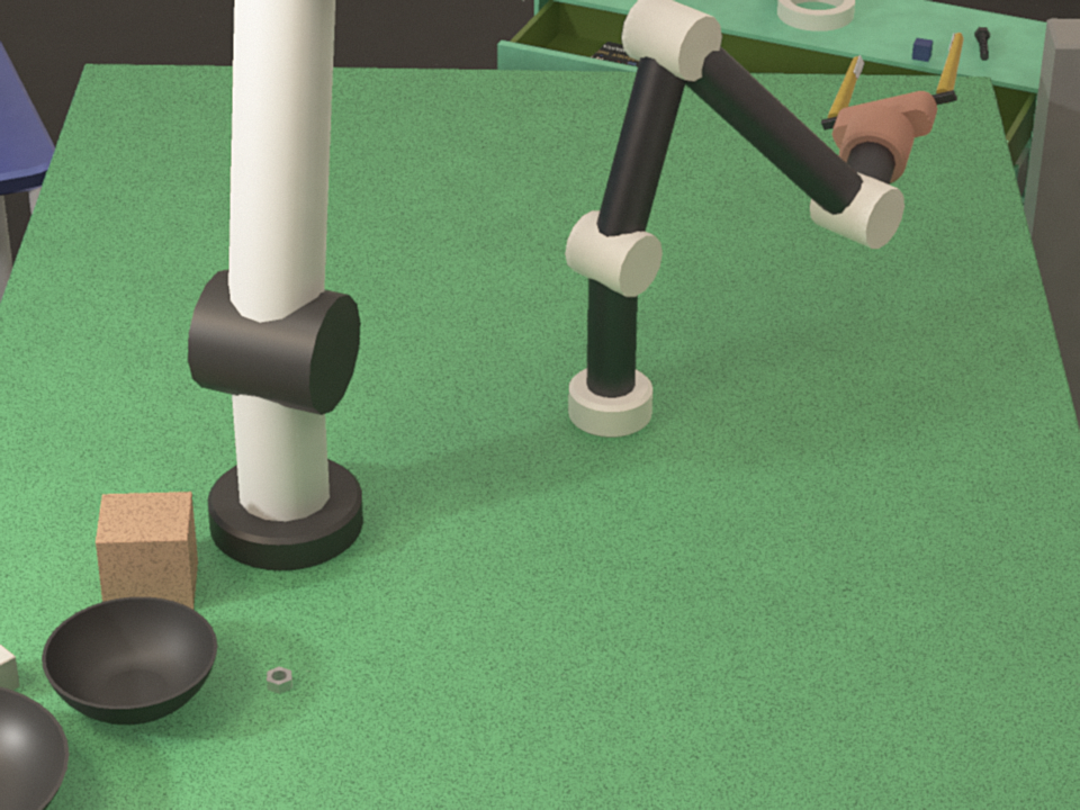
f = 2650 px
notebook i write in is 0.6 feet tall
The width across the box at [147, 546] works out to 0.3 feet.
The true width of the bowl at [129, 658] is 0.4 feet.
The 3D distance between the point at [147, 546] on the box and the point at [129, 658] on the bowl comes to 0.3 feet.
